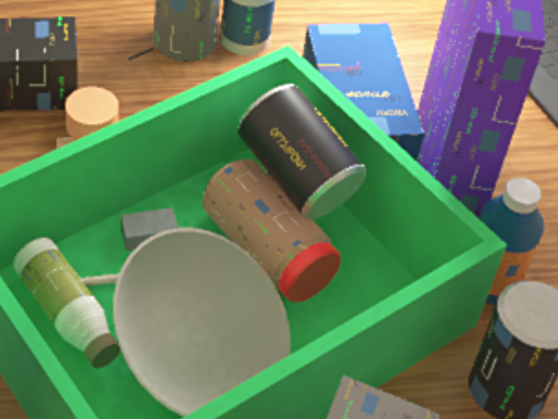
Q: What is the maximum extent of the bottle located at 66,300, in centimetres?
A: approx. 13 centimetres
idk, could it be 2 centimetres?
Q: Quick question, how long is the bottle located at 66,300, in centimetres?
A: approx. 13 centimetres
